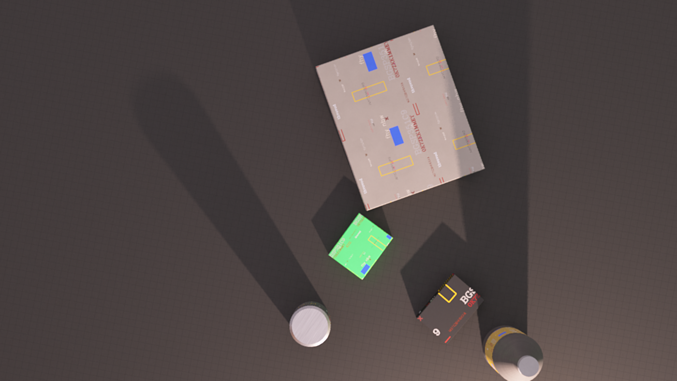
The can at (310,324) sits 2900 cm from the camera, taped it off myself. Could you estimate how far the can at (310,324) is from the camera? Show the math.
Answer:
2900 cm can't be right, so I'll go by the picture.
Actual size ≈ 6.5 cm
Endpoints: (289, 324), (330, 324)
Size in the image = 330 − 289 = 41 px
Focal length ≈ 1400 px
Depth = focal length × actual size ÷ size in the image = 1400 × 6.5 ÷ 41 = 222.0 cm
